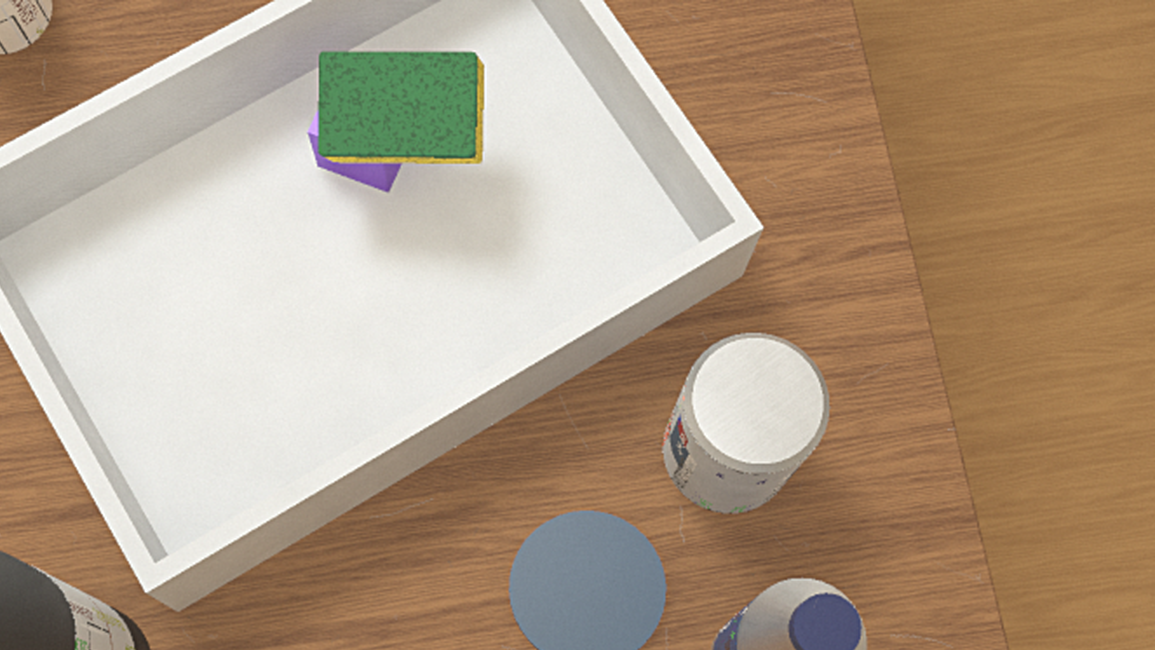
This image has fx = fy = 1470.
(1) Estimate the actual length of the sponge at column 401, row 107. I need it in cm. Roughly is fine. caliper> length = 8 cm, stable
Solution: The longest visible dimension of the sponge at column 401, row 107 is 8 cm.
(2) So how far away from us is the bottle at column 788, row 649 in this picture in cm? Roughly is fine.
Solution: Along the camera's viewing axis, the bottle at column 788, row 649 is 59 cm out.
